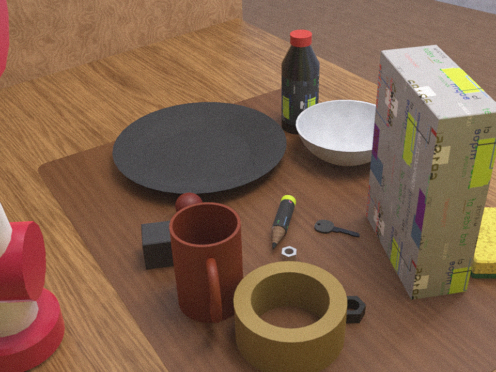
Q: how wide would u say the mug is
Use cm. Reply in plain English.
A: 6.8 cm, roughly.
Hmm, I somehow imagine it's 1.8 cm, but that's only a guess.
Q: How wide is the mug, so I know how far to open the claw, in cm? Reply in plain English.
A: Approximately 6.8 cm.
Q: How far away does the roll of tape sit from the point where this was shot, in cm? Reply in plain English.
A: Somewhere near 60 cm.
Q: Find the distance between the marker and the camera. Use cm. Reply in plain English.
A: Somewhere near 79.4 cm.
